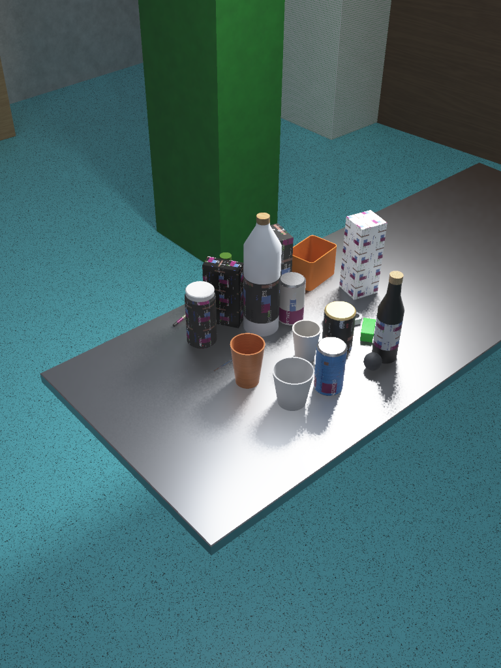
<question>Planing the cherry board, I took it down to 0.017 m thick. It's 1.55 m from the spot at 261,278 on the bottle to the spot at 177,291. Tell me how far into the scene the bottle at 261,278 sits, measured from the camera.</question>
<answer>~1.7 m</answer>
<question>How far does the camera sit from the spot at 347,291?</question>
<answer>~1.95 m</answer>
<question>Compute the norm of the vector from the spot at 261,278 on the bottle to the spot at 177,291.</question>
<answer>1.55 m</answer>
